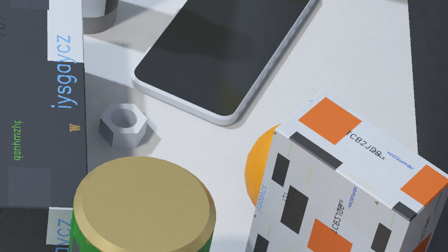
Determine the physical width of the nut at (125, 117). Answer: 1.1 inches
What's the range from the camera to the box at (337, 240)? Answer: 31.9 inches
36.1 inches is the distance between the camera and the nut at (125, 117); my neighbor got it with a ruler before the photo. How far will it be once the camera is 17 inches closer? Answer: 19.1 inches
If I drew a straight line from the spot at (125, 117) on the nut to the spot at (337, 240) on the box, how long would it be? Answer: 8.5 inches
